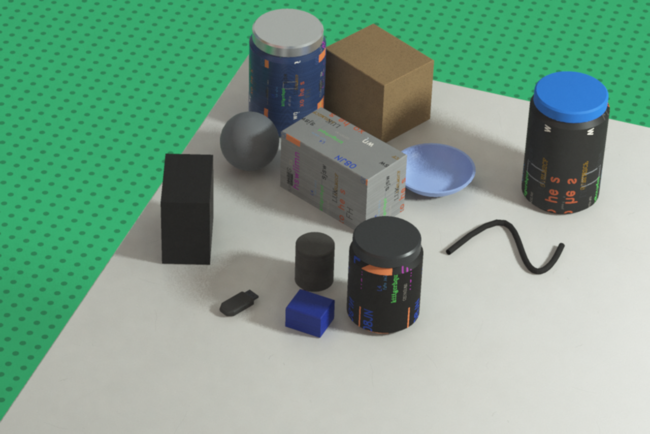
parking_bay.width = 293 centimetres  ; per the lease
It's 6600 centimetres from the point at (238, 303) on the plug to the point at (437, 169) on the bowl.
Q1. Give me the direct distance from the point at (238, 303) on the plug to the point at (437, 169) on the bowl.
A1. 6600 centimetres can't be right. It looks like about 33 centimetres.

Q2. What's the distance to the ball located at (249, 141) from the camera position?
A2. Around 251 centimetres.

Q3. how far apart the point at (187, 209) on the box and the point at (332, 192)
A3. About 18 centimetres, straight-line.

